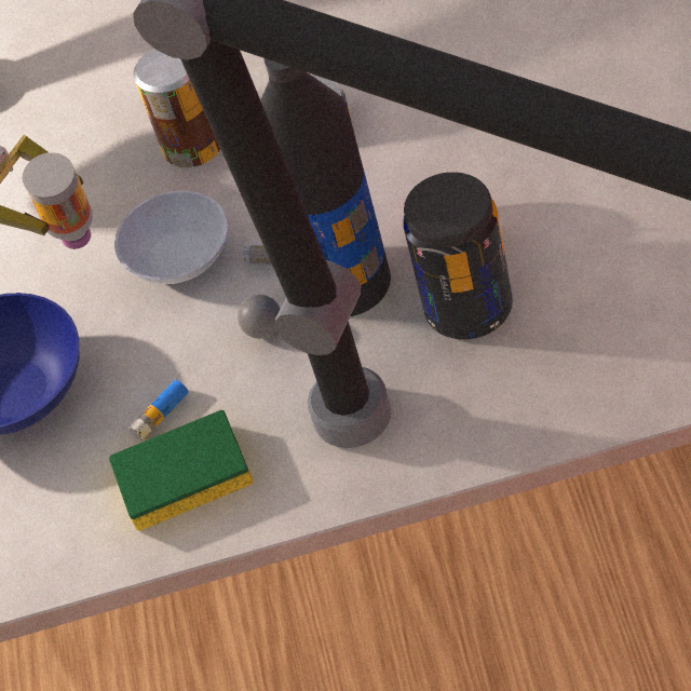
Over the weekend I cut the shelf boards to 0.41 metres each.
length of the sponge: 0.11 metres
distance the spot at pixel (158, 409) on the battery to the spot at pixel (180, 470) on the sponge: 0.08 metres
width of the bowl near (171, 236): 0.11 metres
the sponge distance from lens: 1.68 metres
